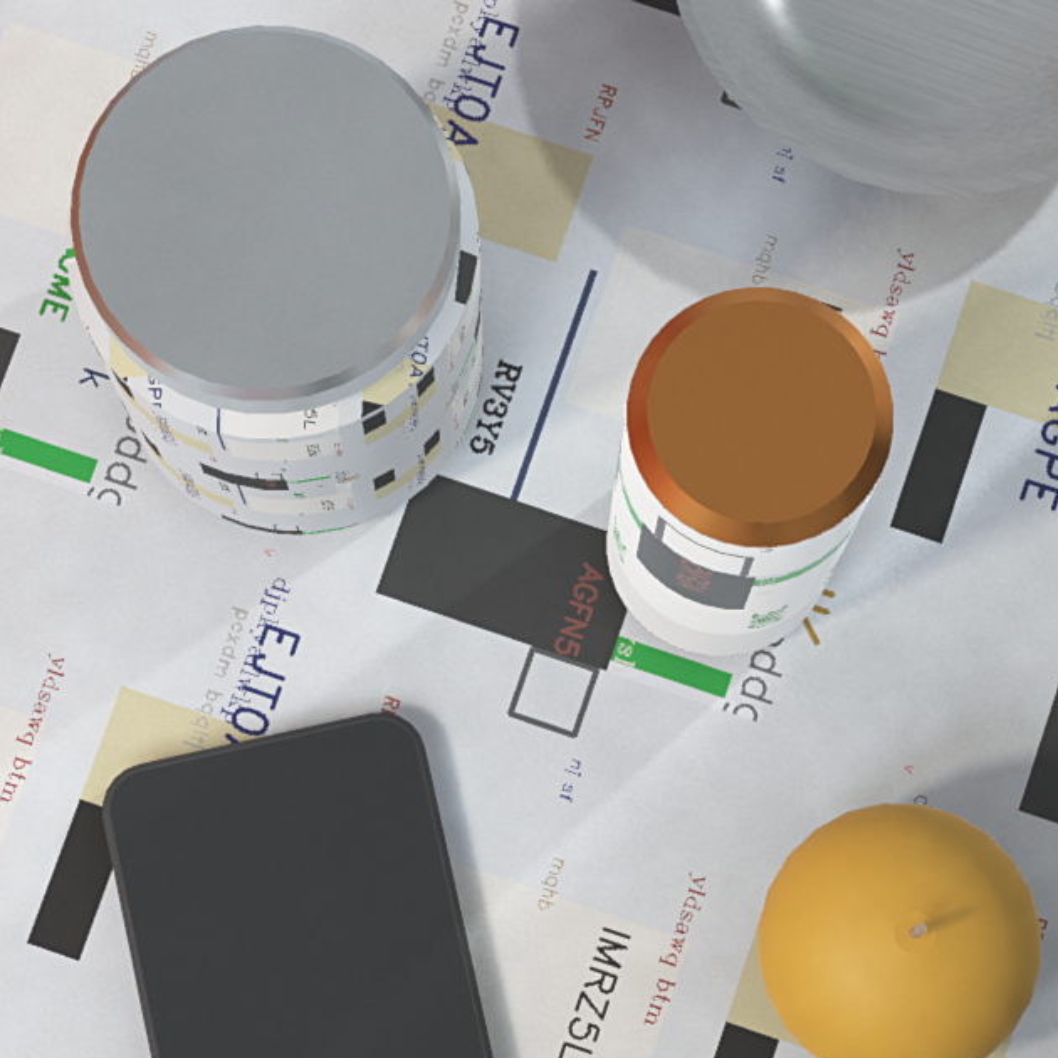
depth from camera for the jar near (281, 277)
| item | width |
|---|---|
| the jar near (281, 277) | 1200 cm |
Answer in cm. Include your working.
1200 cm can't be right, so I'll go by the picture.
Actual size ≈ 8.5 cm
Opposite edges: (70, 287), (480, 272)
Apparent size = √((480 − 70)² + (287 − 272)²) = 410 px
Focal length ≈ 3190 px
Depth = focal length × actual size ÷ apparent size = 3190 × 8.5 ÷ 410 = 66.1 cm
